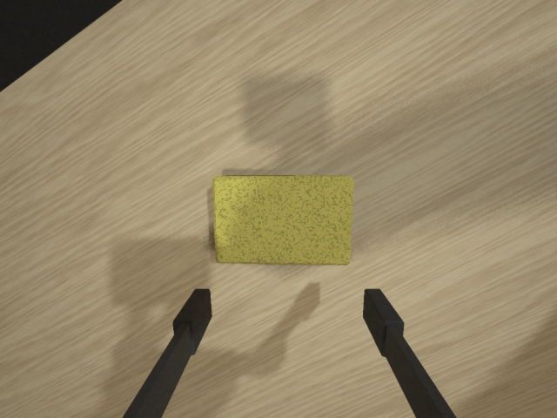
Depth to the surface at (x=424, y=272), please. 0.212 meters
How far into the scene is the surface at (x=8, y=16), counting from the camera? 0.439 meters
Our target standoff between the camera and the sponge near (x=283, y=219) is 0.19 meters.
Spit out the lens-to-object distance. 0.176 meters
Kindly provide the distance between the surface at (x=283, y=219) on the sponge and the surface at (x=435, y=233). 0.131 meters
